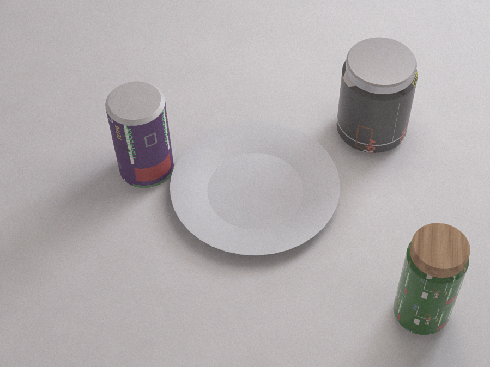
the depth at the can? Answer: around 94.4 centimetres
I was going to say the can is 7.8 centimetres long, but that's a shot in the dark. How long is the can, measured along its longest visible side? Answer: around 13.1 centimetres
